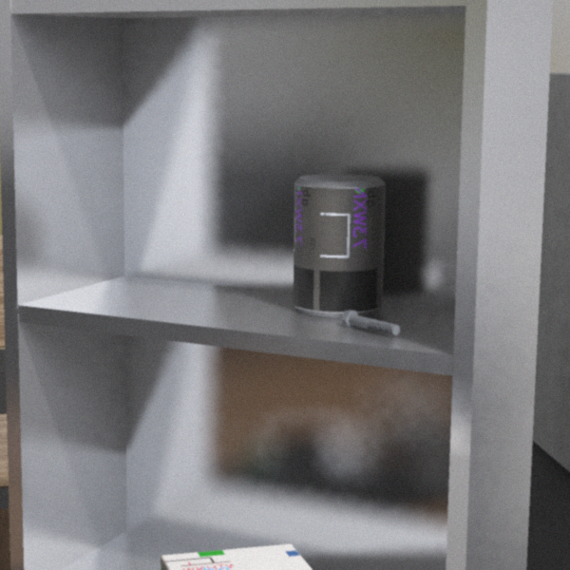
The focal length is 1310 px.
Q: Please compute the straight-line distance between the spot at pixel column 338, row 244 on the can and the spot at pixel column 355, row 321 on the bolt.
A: Approx. 2.8 in.
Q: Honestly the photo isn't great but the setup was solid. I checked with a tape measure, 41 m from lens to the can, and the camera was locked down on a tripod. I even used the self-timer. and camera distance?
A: About 41.4 in, going by the photo. Is 41 m a typo?
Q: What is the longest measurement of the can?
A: Approx. 4.6 in.
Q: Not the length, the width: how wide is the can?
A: Approx. 2.8 in.
